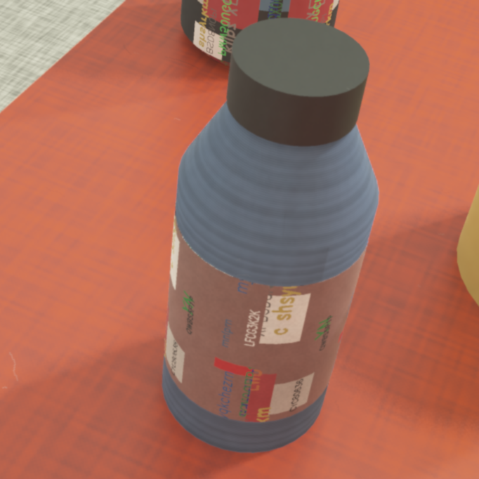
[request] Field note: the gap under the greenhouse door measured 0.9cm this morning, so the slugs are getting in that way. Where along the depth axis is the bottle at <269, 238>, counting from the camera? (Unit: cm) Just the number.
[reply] 21.3
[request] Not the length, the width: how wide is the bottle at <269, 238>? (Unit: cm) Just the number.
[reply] 4.7
